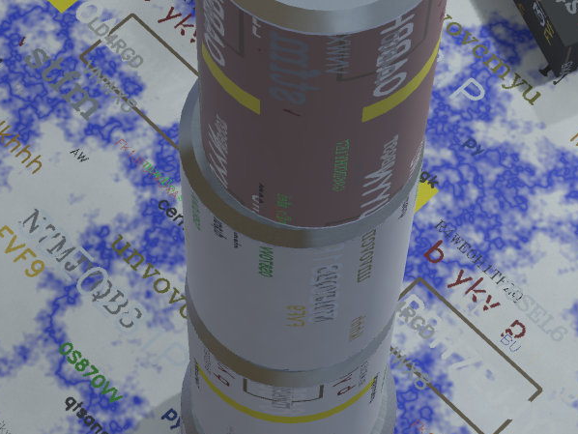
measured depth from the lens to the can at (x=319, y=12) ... 502 mm
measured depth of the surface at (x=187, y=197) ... 635 mm
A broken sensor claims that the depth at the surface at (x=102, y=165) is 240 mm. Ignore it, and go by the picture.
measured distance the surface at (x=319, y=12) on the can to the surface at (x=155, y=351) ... 422 mm
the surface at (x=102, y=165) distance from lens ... 942 mm
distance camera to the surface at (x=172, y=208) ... 933 mm
